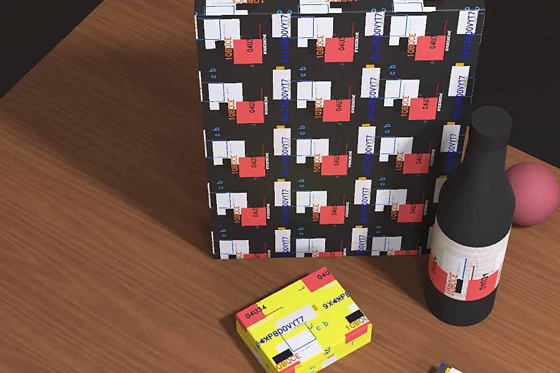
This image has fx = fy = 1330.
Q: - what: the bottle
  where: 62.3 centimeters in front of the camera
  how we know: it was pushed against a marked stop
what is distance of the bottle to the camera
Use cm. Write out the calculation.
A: Depth = 62.3 cm, as given
No estimate is needed, so the answer is 62.3 cm.
